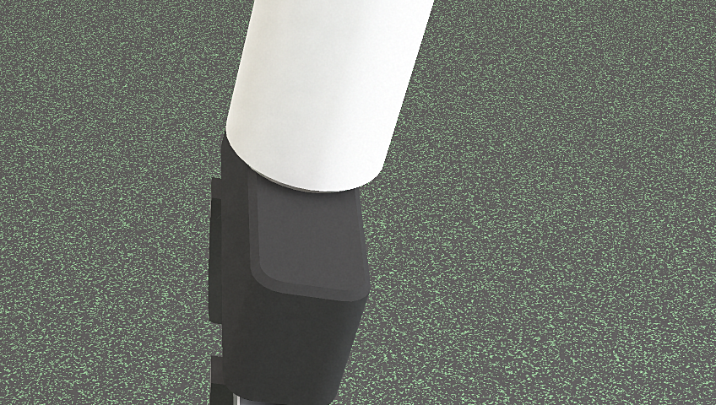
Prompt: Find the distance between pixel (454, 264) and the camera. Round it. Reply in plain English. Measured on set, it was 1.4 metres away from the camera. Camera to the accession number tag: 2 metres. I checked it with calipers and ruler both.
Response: The camera is separated from pixel (454, 264) by 1.4 metres.

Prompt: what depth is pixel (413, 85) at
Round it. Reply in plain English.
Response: Relative to the camera, pixel (413, 85) sits at a depth of 1.86 metres.

